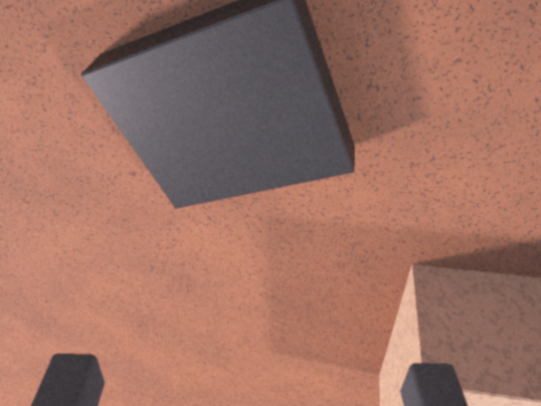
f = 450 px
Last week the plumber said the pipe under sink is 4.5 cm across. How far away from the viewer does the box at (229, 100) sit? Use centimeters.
17.4 cm
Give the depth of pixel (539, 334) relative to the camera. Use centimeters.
22 cm
